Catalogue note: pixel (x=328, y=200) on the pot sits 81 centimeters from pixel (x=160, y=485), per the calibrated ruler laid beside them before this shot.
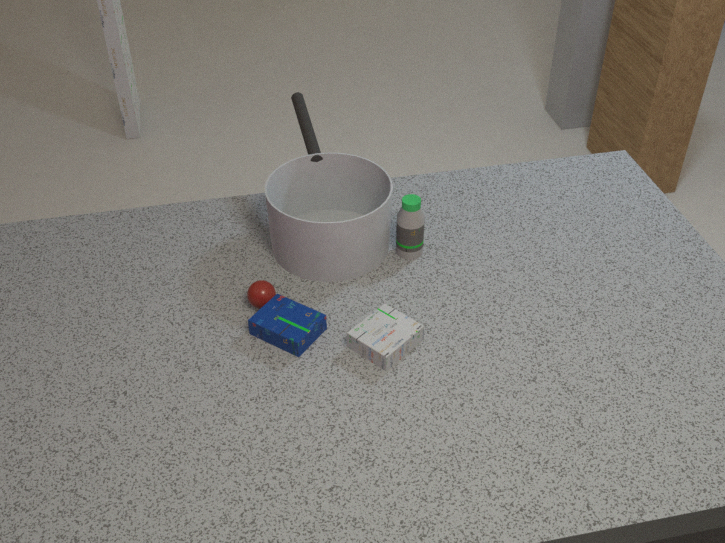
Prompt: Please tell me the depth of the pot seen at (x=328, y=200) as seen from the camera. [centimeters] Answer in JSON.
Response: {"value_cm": 188.6}

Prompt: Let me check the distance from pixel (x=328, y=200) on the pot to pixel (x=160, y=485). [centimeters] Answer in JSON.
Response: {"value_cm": 81}

